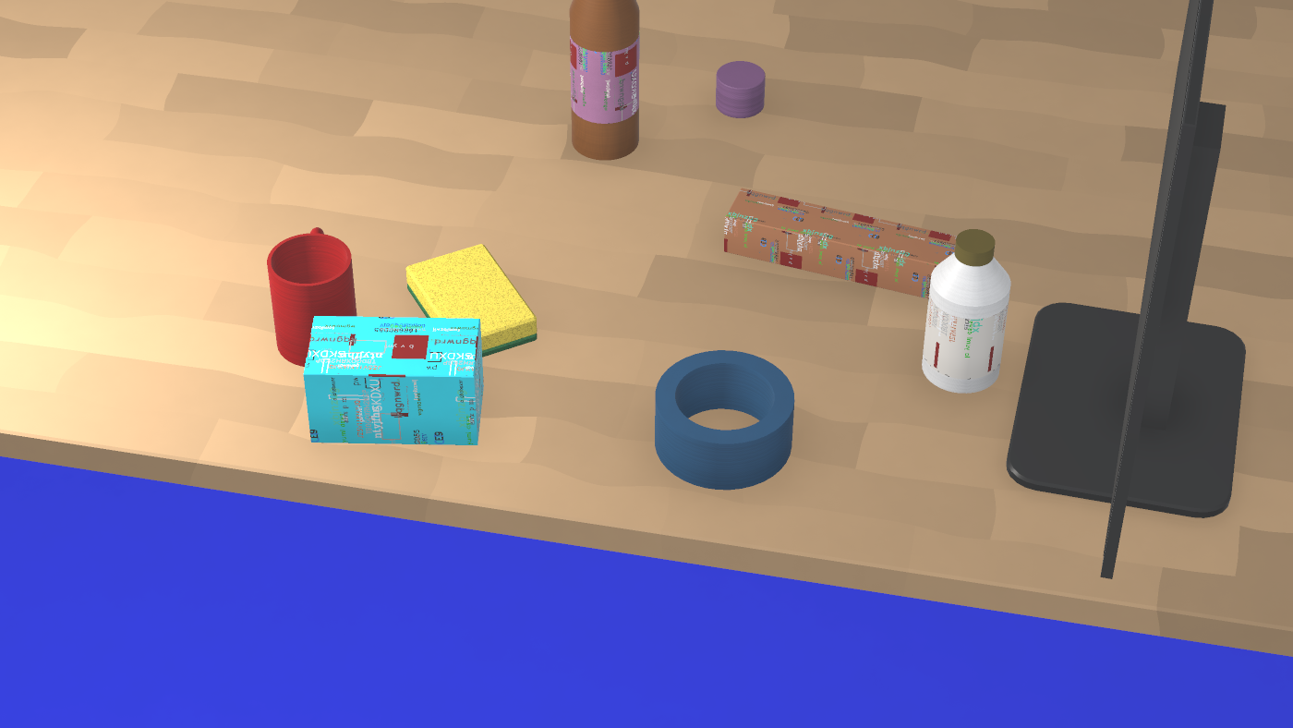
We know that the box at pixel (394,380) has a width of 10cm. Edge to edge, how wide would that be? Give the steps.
Physical span = 10.0 cm, as given
Answer: 10.0 cm
